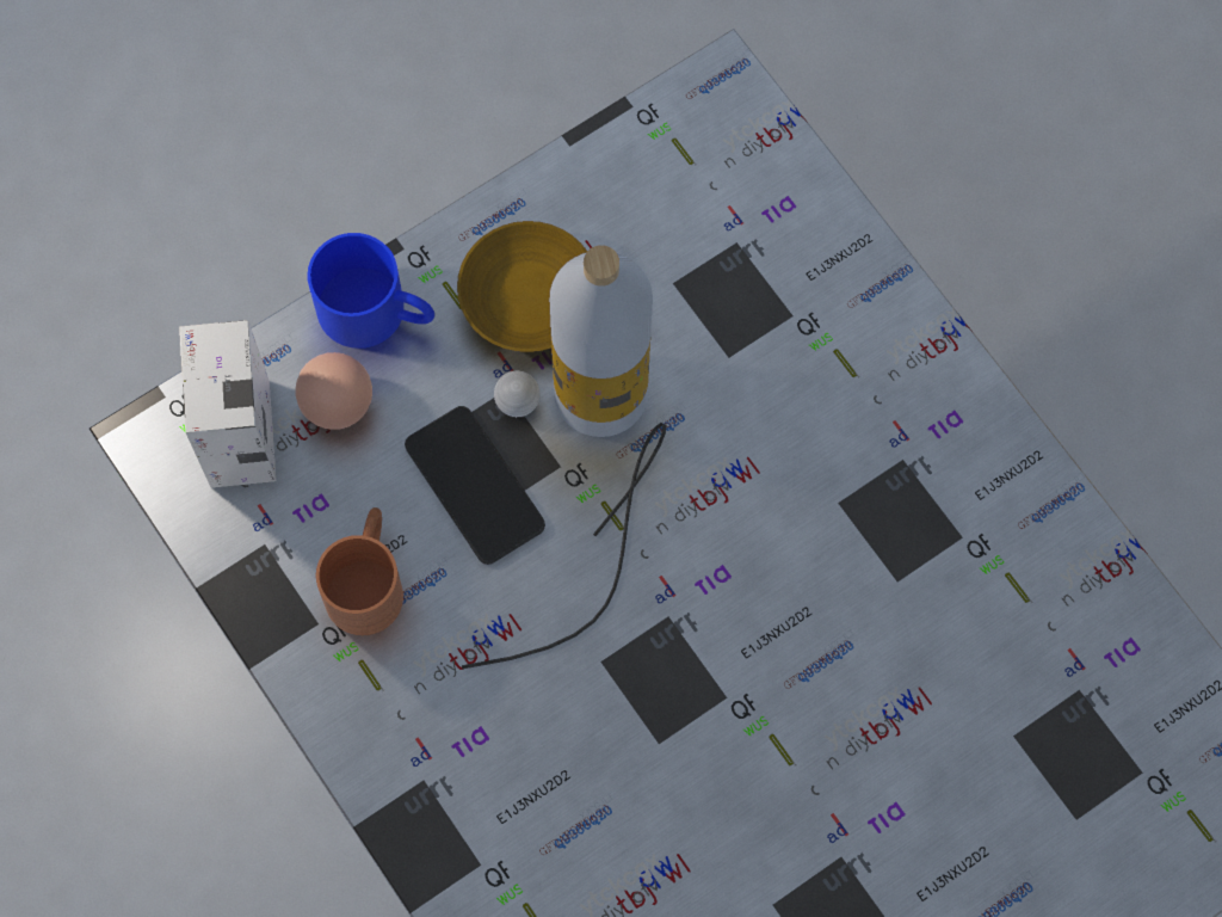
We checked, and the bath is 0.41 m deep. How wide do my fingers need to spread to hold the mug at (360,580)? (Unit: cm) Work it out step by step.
Distance from the camera: about 232.0 cm
Endpoints: (317, 586), (395, 564)
Apparent span = sqrt((395 - 317)^2 + (586 - 564)^2) = 81 px
Focal length: about 2560 px
Physical span = distance from the camera * apparent span / focal length = 232.0 * 81 / 2560 = 7.3 cm
